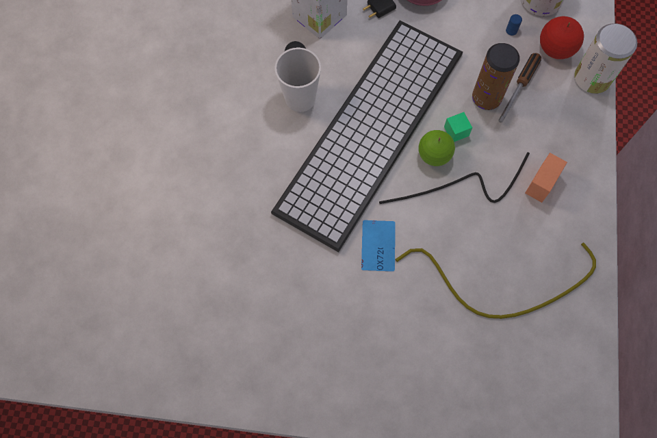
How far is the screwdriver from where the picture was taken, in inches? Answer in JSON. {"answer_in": 49.8}
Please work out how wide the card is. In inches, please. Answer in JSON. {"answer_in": 2.1}
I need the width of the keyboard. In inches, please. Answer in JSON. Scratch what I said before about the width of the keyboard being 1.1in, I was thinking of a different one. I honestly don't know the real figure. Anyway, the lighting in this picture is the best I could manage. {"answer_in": 5}
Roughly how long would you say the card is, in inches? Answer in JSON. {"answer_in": 3.3}
